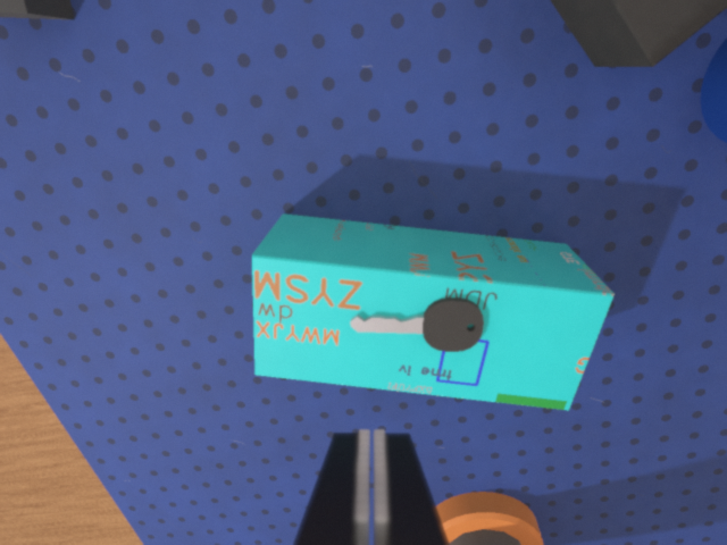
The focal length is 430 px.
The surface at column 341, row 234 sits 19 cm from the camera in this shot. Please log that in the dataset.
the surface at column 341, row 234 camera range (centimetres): 19
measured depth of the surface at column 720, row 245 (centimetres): 20
